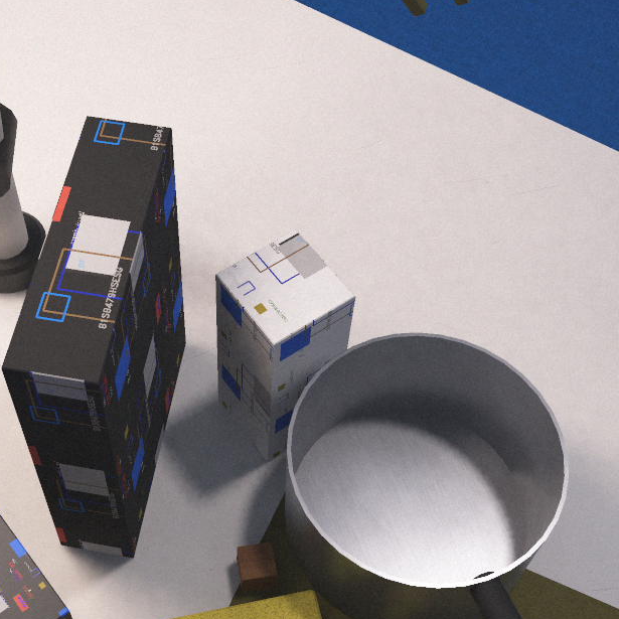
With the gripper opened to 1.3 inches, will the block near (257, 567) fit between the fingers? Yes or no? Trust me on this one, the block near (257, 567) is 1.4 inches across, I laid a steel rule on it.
No.
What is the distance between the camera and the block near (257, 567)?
44.6 inches.
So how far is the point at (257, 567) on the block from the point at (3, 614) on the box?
12.2 inches.
